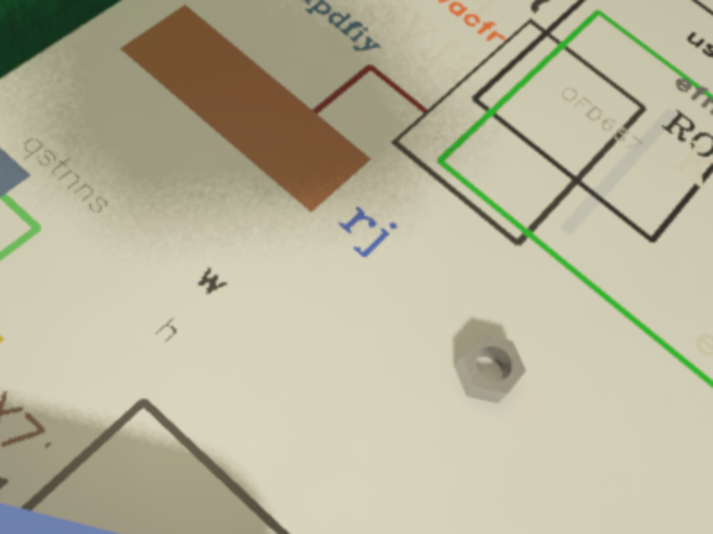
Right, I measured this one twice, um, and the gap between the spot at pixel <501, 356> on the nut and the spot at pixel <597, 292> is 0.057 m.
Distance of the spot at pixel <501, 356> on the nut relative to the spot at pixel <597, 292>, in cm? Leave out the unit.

5.7

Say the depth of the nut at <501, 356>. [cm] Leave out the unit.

33.3

